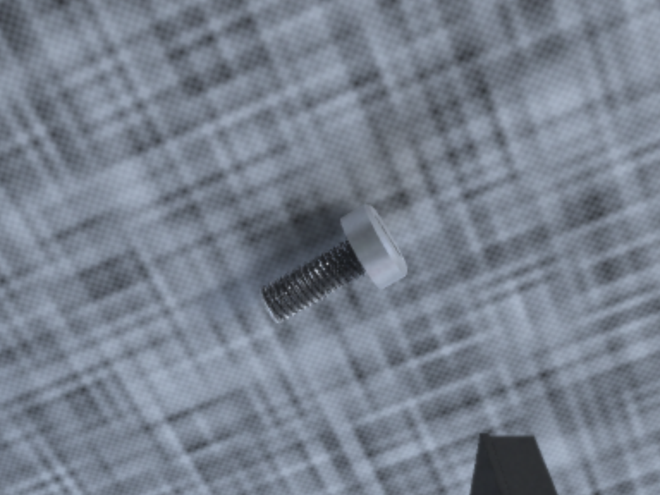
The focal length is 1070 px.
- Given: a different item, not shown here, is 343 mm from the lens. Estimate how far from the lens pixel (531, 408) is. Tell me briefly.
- About 228 mm from the camera.
